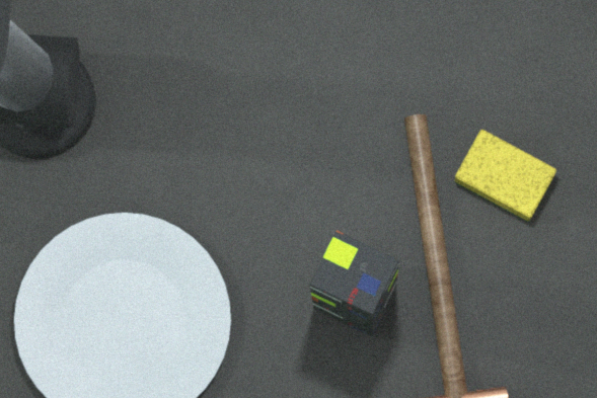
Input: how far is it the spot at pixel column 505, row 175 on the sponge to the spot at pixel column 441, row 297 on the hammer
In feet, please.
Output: 0.5 ft
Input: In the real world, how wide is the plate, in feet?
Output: 0.8 ft
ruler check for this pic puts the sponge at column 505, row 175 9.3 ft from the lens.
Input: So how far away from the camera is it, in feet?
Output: 9.3 ft
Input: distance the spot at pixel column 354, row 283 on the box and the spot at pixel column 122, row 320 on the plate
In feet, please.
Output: 1.1 ft
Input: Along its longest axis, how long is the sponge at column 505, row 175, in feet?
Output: 0.3 ft
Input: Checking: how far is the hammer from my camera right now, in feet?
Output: 9.3 ft
